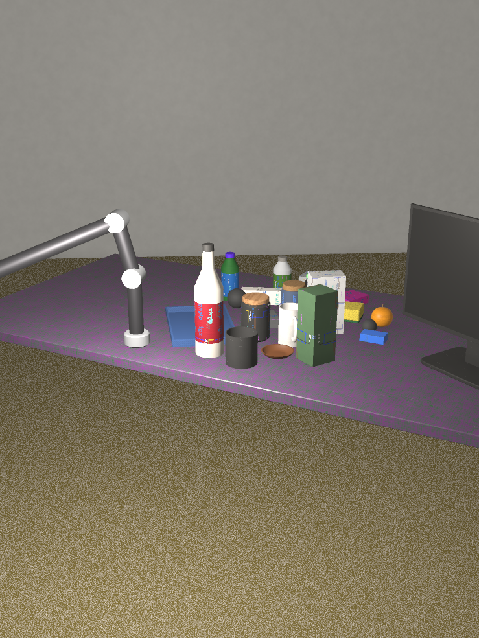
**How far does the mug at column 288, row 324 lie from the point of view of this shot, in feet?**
Its depth is about 6.8 feet.

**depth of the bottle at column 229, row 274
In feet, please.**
Around 8 feet.

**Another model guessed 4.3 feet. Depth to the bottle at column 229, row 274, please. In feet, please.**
It's 8 feet away.

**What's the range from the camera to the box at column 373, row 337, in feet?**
That's 6.9 feet.

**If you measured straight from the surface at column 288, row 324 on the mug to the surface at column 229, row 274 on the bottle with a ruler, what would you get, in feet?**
My estimate is 1.4 feet.

